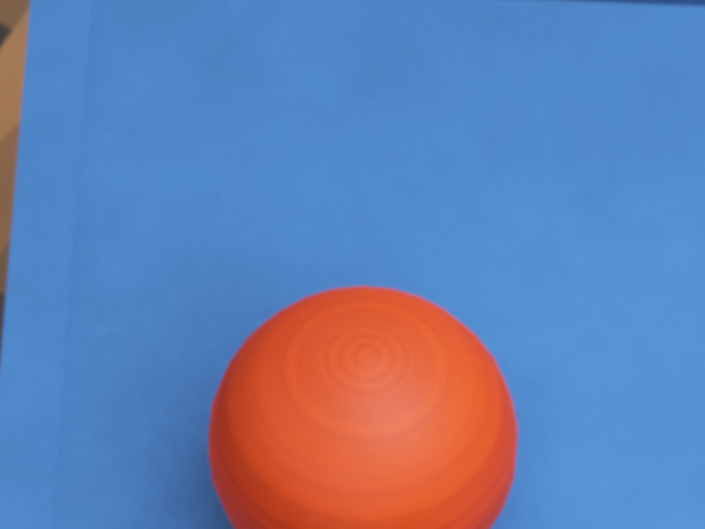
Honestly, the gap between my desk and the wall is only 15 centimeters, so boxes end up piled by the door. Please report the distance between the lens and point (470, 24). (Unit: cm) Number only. 110.2
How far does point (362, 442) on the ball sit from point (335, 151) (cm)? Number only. 11.4
